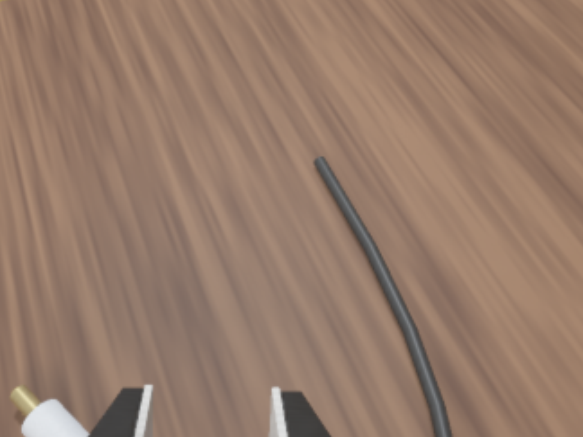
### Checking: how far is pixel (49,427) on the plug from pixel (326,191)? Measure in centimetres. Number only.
11.4

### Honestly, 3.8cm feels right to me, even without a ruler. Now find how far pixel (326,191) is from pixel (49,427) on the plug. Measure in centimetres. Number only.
11.4

